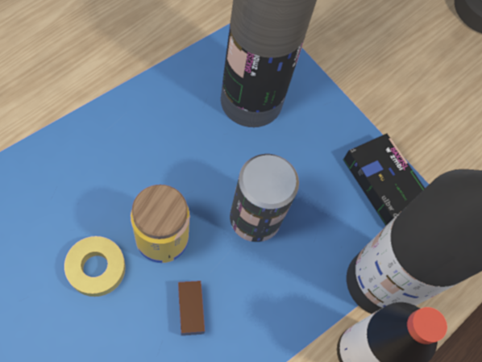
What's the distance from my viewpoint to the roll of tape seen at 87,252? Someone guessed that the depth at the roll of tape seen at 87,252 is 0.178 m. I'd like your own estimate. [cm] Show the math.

True span ≈ 7.0 cm
Opposite edges: (64, 266), (124, 266)
Apparent span = 124 − 64 = 60 px
Focal length ≈ 550 px
Distance = focal length × true span ÷ apparent span = 550 × 7.0 ÷ 60 = 64.2 cm
